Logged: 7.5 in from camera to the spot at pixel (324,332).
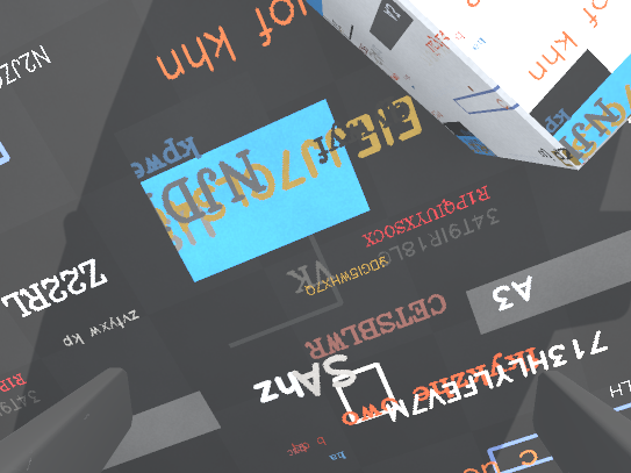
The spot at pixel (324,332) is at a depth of 7.5 in.
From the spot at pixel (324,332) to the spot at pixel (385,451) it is 3 in.
